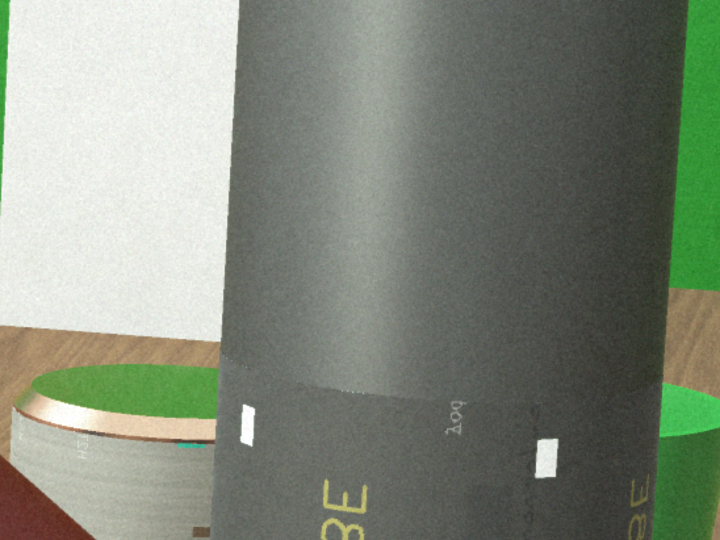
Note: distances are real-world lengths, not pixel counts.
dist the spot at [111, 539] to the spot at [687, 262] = 82.7 inches
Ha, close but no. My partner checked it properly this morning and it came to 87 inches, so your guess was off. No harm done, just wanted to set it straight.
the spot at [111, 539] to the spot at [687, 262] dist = 87 inches
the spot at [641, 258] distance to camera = 42.6 inches
